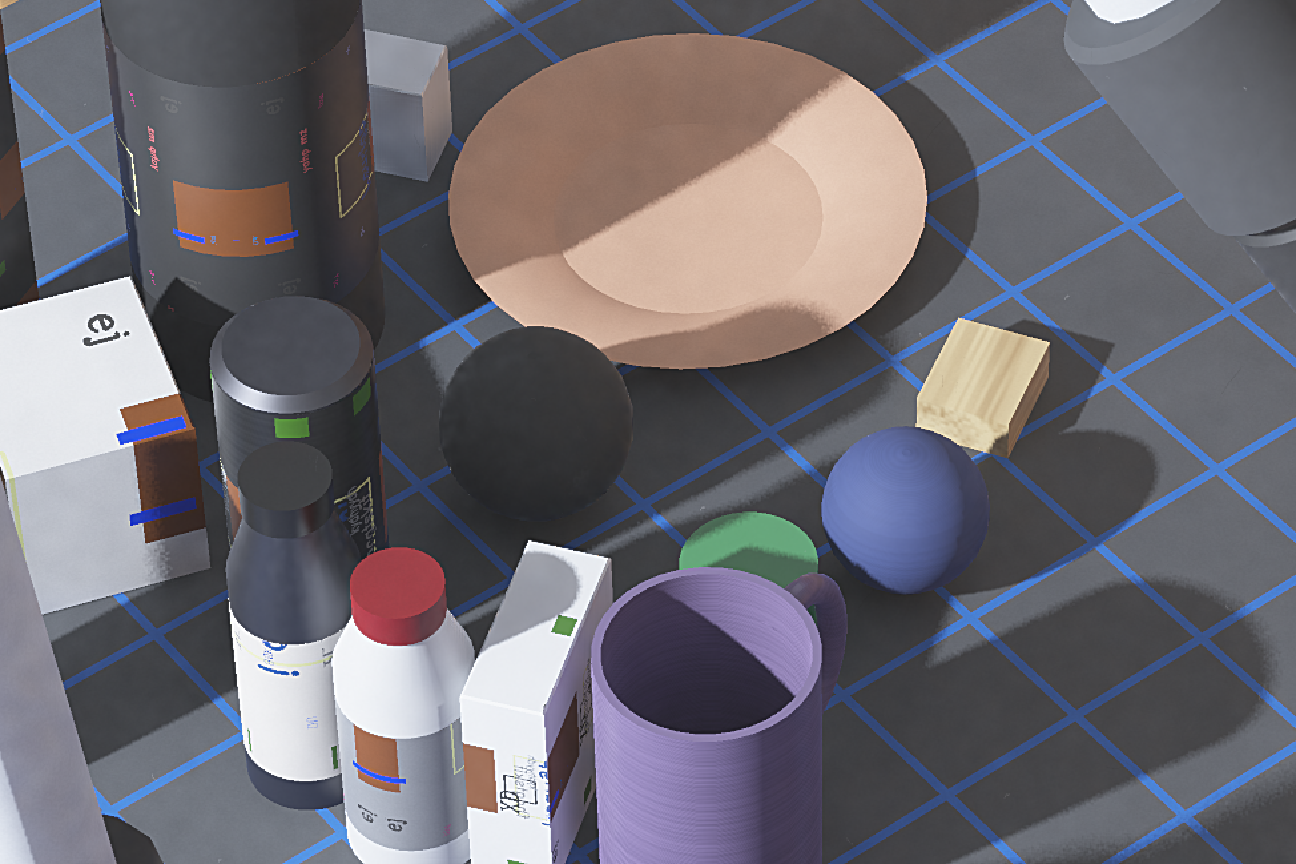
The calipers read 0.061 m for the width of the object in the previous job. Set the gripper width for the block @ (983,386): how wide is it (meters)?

Around 0.04 m

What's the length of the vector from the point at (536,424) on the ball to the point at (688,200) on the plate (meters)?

Around 0.18 m

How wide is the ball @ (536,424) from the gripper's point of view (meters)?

Around 0.07 m

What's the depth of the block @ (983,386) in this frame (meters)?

Around 2.07 m

